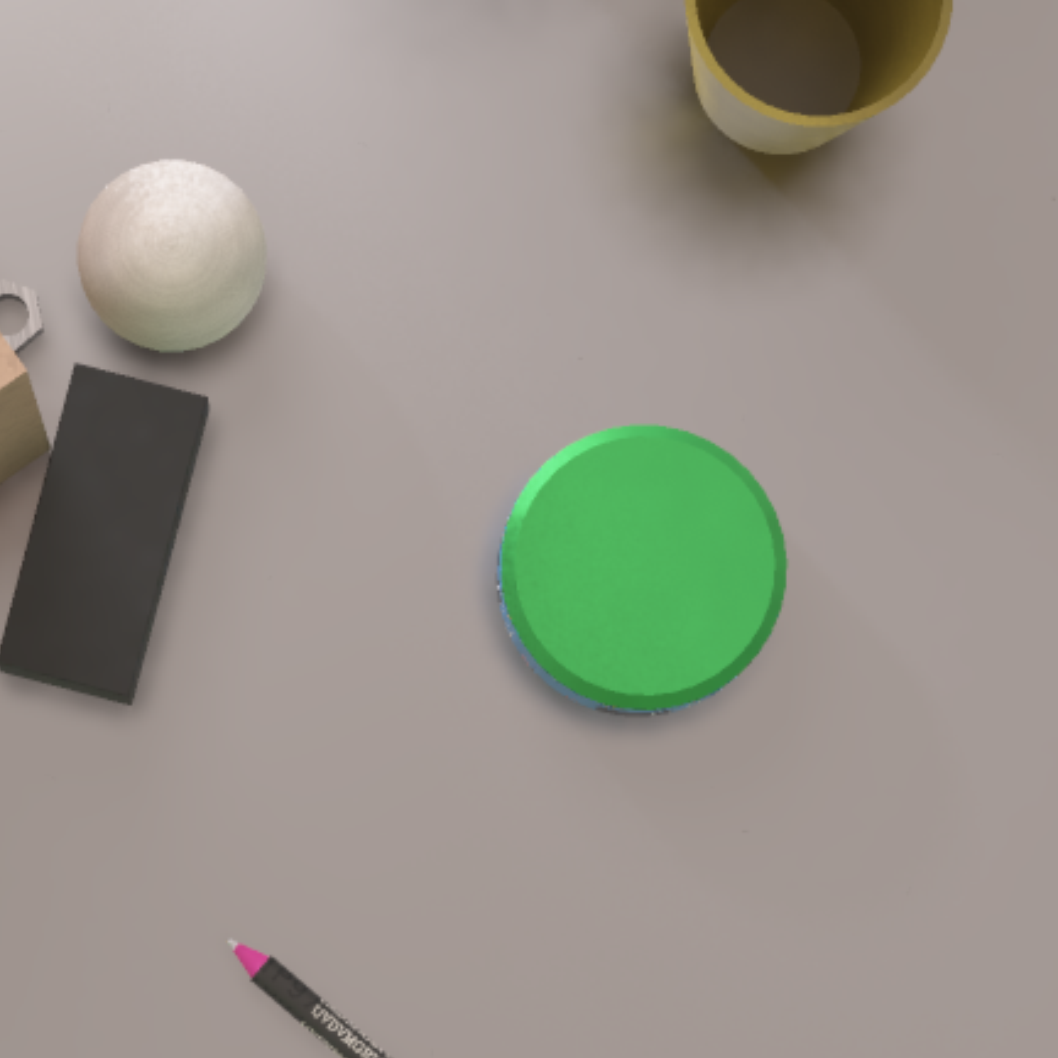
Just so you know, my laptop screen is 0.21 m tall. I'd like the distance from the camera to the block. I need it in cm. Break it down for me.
Actual size: about 4.1 cm
Edge pixels: (34, 516), (169, 551)
Apparent size = sqrt((169 - 34)^2 + (551 - 516)^2) = 139 px
Focal length: about 5200 px
Distance = focal length * actual size / apparent size = 5200 * 4.1 / 139 = 153.4 cm
